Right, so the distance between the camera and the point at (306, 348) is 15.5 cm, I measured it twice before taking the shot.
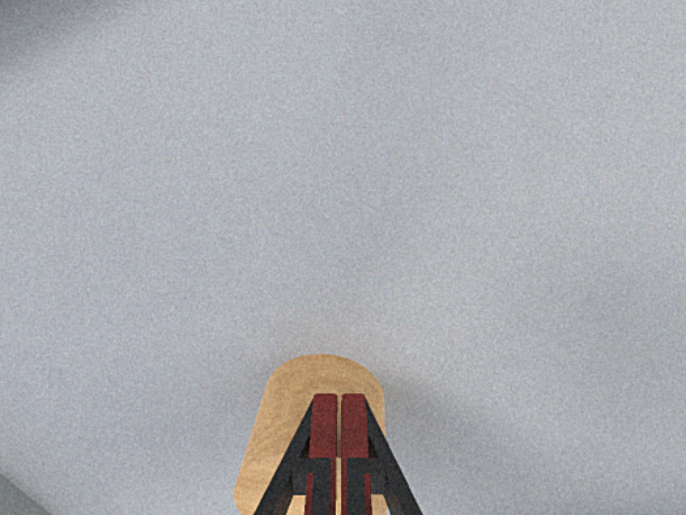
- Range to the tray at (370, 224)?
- About 13.1 cm
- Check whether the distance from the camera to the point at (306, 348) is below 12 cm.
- No
